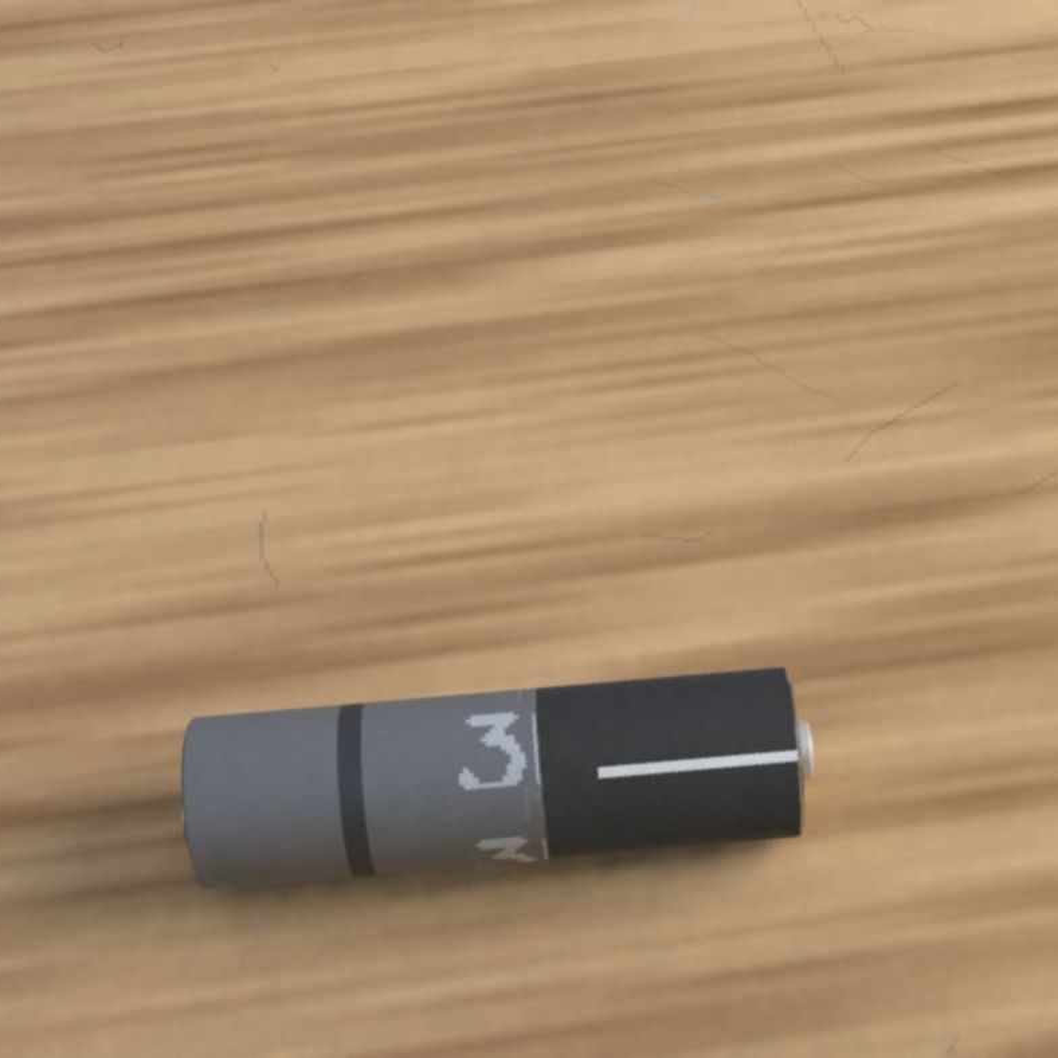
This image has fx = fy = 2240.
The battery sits 18 cm from the camera.
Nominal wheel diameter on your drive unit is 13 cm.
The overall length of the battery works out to 5 cm.
